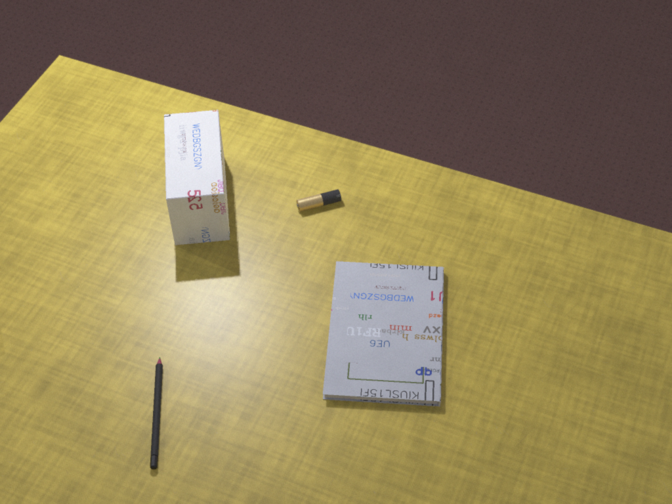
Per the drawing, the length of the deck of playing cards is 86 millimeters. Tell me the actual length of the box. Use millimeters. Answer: 150 millimeters
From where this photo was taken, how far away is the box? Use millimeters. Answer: 1205 millimeters
